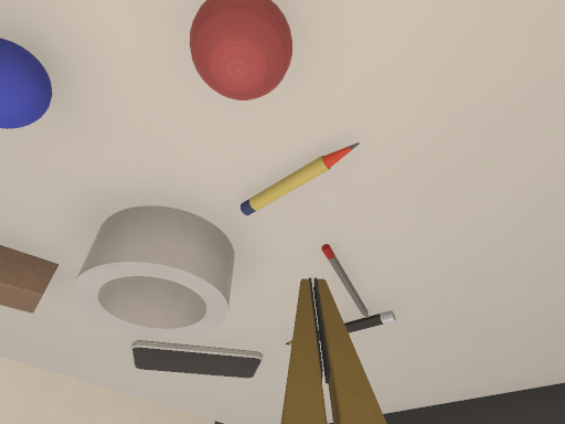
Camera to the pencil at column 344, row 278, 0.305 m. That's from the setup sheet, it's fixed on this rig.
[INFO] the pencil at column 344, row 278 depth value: 0.305 m
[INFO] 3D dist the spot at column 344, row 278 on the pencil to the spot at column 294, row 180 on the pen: 0.123 m
